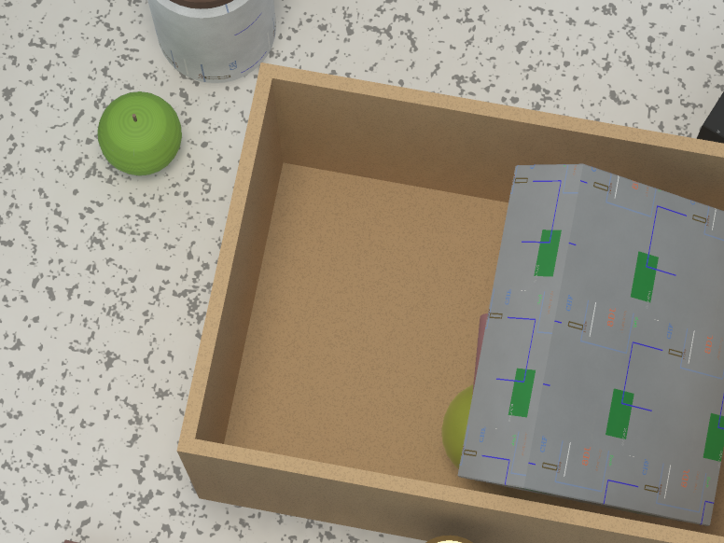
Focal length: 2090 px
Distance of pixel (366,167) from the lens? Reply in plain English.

That's 149 cm.

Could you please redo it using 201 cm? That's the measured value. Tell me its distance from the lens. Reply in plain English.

It's 201 cm away.

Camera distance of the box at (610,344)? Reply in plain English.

That's 174 cm.

